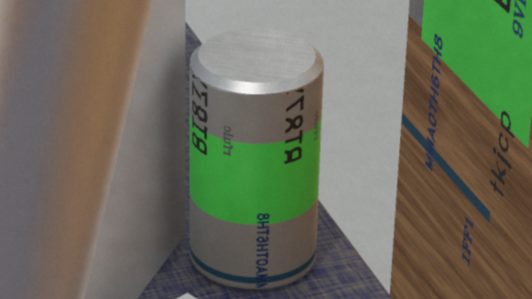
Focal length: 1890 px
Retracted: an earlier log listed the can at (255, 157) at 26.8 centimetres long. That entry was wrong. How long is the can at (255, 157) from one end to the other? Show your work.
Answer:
Depth ≈ 95.5 cm
Edges: (256, 28), (256, 290)
Size in pixels = 290 − 28 = 262 px
True size = depth × size in pixels ÷ focal length = 95.5 × 262 ÷ 1890 = 13.2 cm
